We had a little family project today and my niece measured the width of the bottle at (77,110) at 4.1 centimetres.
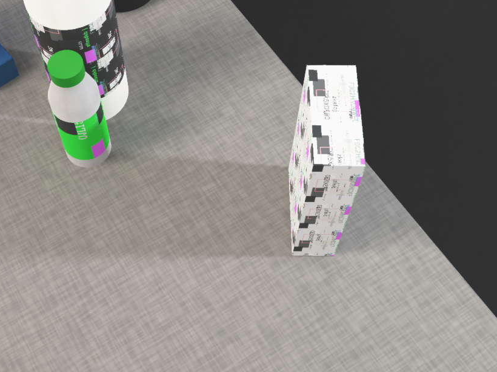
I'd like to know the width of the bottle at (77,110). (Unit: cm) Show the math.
Physical size = 4.1 cm (from the question)
So the width is 4.1 cm.
